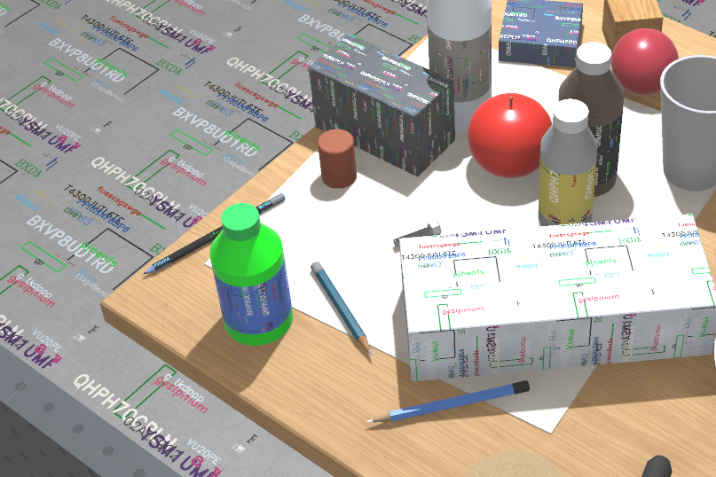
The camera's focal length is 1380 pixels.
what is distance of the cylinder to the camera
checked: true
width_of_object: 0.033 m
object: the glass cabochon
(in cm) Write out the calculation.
Physical size ~ 3.3 cm
Edge pixels: (319, 160), (354, 157)
Size in pixels = sqrt((354 - 319)**2 + (160 - 157)**2) = 35 px
Depth = focal length * physical size / size in pixels = 1380 * 3.3 / 35 = 130.1 cm
